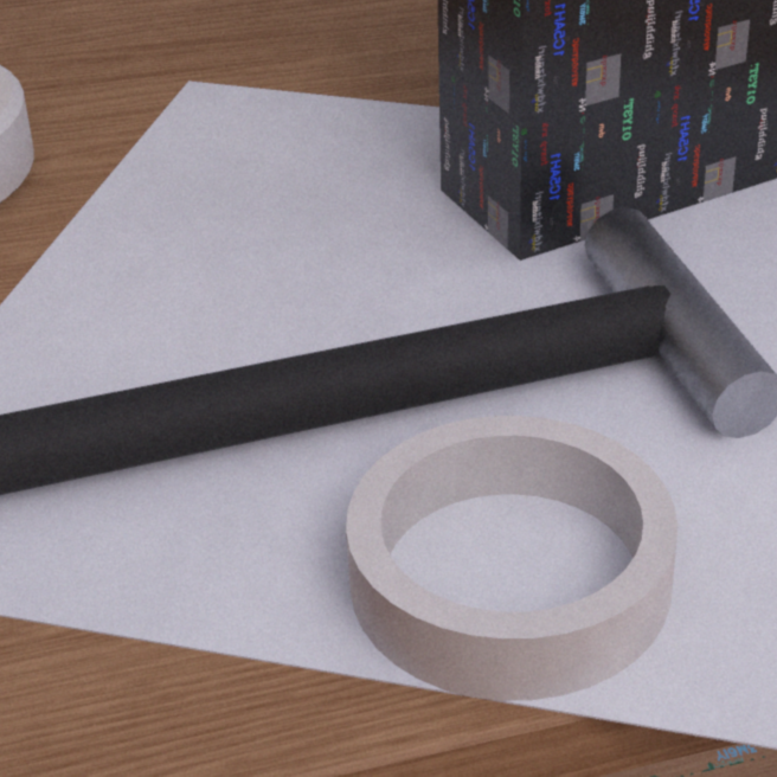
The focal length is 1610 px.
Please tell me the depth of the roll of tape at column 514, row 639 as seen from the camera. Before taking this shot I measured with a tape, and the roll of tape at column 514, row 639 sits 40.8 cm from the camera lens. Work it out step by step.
Distance = 40.8 cm (your figure)
No estimate is needed, so the answer is 40.8 cm.
